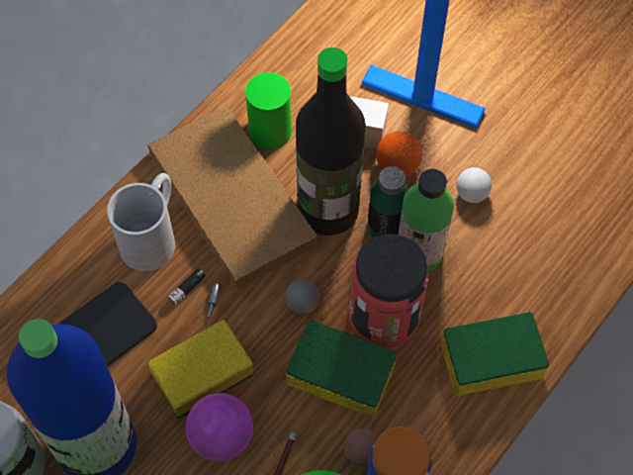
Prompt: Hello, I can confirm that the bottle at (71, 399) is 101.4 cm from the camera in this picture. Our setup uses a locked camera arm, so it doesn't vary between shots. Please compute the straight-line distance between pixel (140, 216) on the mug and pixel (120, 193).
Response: 7 cm

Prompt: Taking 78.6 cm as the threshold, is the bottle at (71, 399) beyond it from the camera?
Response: Yes

